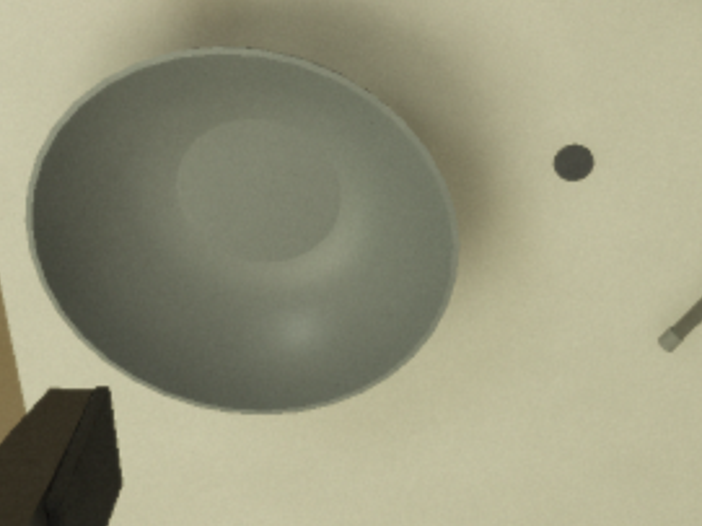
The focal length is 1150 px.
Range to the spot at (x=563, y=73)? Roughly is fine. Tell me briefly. About 52 centimeters.
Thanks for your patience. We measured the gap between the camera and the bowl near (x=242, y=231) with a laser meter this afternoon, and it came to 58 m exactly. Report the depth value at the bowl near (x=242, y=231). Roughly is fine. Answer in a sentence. About 58 centimeters, going by the photo. Is 58 m a typo?
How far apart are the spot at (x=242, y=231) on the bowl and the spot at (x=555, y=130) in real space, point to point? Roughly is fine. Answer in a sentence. That's roughly 16 centimeters.
